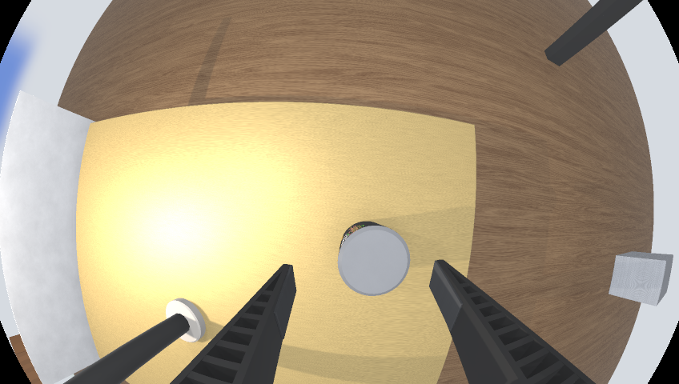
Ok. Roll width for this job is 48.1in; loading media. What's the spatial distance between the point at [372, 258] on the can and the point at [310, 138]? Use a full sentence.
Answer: Measured in 3D, the distance from the point at [372, 258] on the can to the point at [310, 138] is 8.2in.
